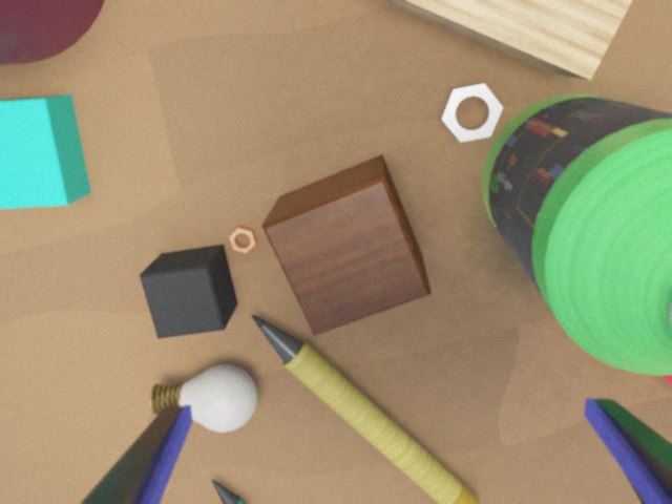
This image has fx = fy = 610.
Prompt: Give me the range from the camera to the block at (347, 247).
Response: 20.6 cm.

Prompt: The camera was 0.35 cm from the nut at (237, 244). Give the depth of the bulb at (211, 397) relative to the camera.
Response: 25.1 cm.

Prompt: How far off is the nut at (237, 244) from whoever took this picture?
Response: 0.35 cm can't be right. It looks like about 25.3 cm.

